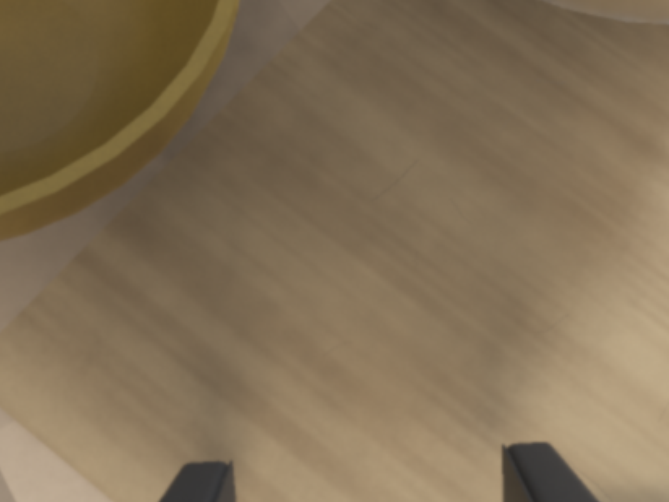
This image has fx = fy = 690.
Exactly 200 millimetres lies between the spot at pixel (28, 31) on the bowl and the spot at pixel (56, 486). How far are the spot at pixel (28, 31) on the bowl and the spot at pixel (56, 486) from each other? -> 200 millimetres
